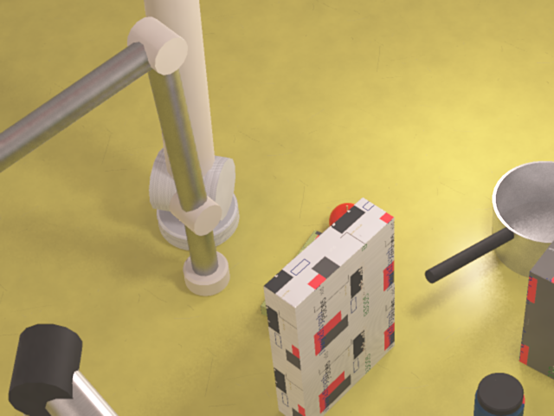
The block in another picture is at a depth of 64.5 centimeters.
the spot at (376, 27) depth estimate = 250.4 centimeters.
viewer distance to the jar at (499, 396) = 179.2 centimeters.
